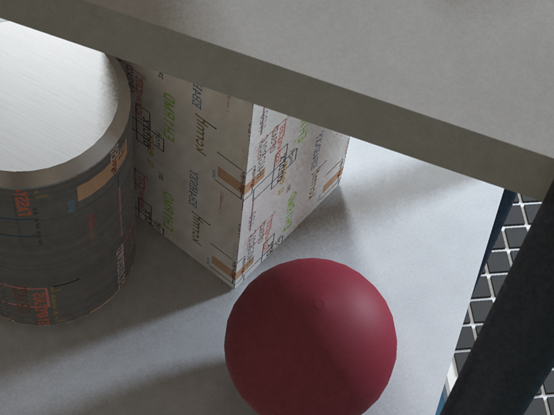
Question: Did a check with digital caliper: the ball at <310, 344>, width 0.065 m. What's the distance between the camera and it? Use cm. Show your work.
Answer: Real size = 6.5 cm, as given
Opposite edges: (249, 283), (371, 405)
Size in pixels = sqrt((371 - 249)**2 + (405 - 283)**2) = 173 px
Focal length ~ 1240 px
Distance from the camera = focal length * real size / size in pixels = 1240 * 6.5 / 173 = 46.6 cm
